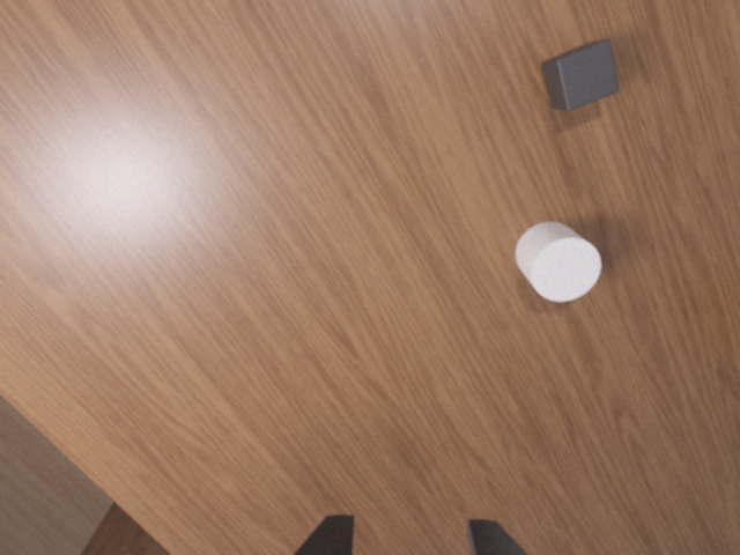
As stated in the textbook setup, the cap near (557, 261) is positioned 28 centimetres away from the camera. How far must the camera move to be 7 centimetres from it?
21 centimetres
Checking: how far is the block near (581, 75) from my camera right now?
around 24.7 centimetres
